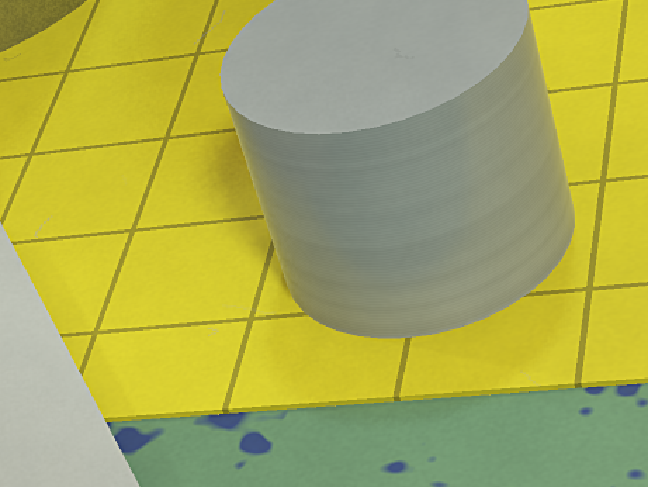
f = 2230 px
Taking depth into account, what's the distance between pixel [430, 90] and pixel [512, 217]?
18 millimeters.
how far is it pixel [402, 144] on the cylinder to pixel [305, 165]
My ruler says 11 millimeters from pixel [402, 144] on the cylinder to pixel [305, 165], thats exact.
11 millimeters.
